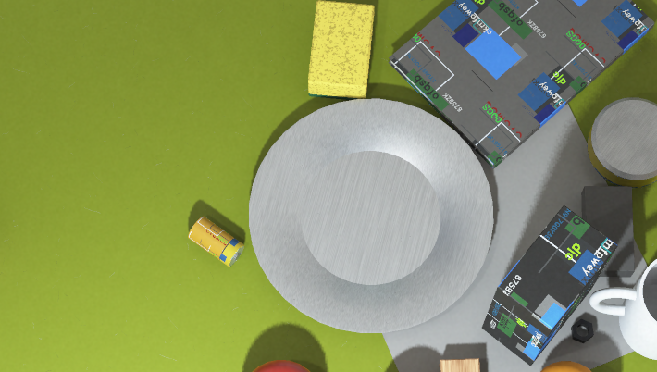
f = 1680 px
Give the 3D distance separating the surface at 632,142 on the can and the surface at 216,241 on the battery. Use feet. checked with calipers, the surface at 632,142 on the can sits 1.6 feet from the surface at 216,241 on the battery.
1.6 feet
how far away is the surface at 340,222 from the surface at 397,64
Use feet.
0.7 feet
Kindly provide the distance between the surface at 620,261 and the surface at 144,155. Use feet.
1.8 feet
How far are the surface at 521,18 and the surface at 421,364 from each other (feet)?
1.4 feet
